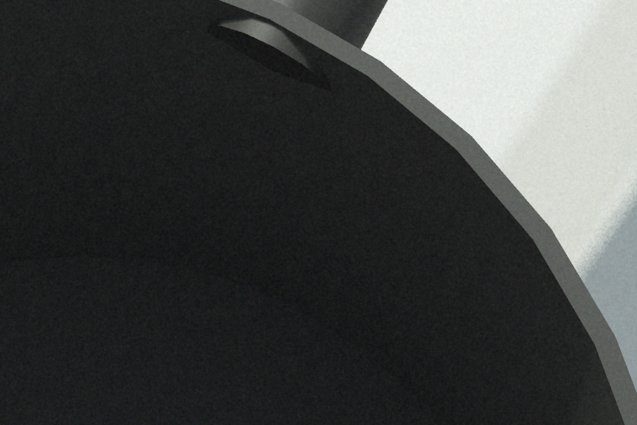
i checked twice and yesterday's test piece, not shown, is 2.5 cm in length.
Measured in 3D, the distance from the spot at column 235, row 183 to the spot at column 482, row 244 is 7 cm.
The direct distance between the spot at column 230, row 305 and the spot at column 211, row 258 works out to 1 cm.
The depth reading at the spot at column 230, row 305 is 34 cm.
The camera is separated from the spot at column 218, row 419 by 33 cm.
